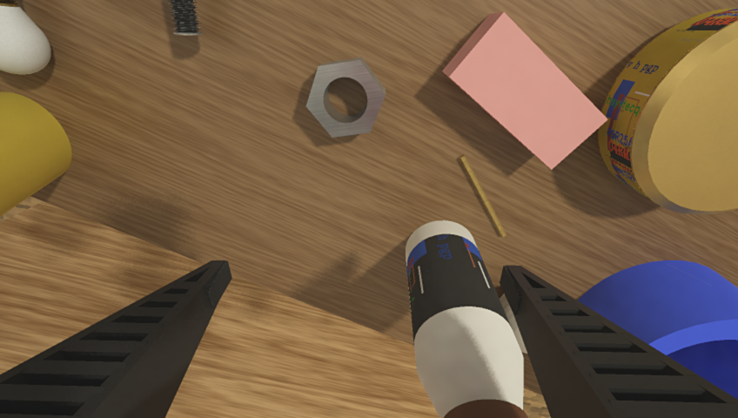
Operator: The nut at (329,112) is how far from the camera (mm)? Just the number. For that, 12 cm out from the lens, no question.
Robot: 120
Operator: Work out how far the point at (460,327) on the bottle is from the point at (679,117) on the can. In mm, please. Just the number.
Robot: 89
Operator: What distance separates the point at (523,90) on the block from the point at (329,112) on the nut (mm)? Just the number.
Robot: 64
